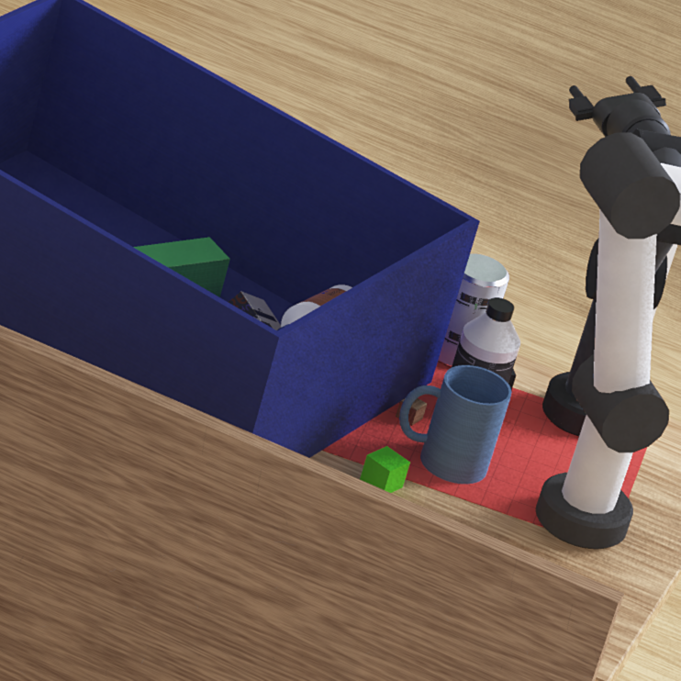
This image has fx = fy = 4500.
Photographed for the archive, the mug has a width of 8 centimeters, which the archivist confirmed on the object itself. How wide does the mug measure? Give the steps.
Physical span ≈ 8.0 cm (from the question)
There's nothing to calculate: the width is 8.0 cm.
